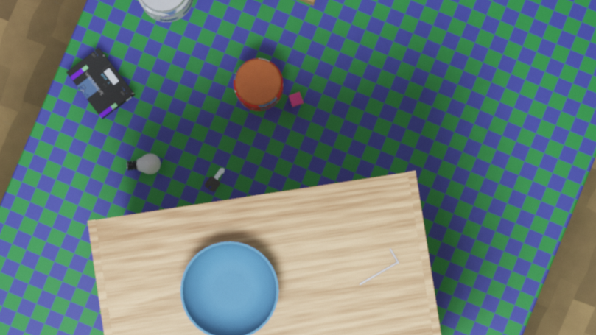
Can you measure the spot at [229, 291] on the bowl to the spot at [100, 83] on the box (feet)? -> Roughly 2.2 ft.
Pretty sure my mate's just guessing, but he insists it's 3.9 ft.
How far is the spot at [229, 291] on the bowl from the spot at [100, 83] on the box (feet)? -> That's roughly 2.2 ft.
